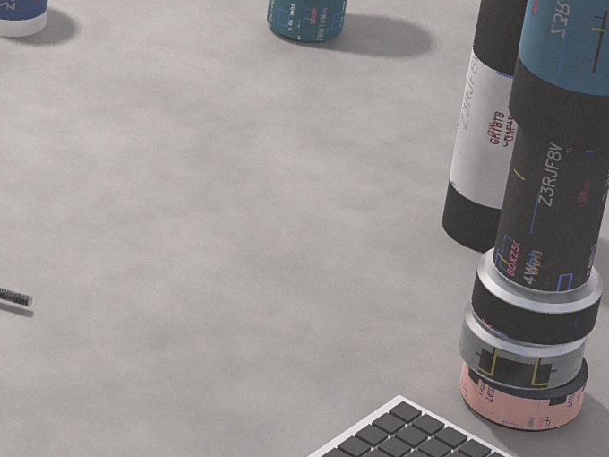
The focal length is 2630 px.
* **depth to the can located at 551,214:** 1.69 m
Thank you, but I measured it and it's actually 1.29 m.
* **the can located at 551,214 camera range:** 1.29 m
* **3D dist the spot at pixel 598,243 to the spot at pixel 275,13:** 0.29 m
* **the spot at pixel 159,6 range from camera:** 1.71 m
